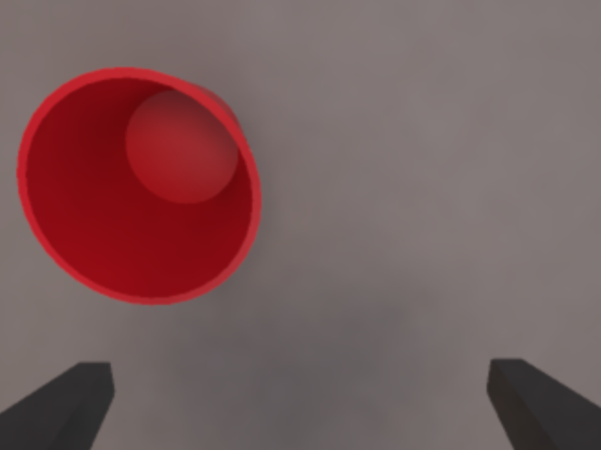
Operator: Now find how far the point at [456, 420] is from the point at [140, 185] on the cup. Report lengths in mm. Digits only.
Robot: 219
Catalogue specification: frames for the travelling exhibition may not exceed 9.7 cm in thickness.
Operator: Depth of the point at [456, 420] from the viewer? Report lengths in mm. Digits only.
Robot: 321
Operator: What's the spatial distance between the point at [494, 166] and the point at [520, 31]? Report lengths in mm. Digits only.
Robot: 57
